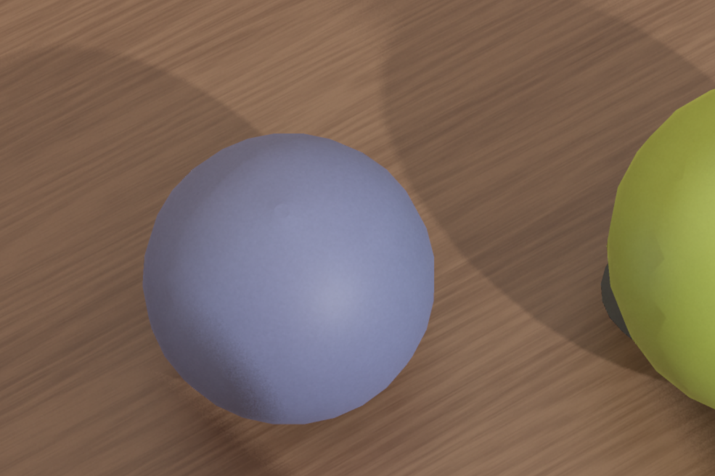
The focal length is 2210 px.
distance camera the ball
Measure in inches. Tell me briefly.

16.2 inches, roughly.

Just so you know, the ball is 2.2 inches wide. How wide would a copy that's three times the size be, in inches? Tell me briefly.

Going by the figure you gave, it's 6.6 inches.

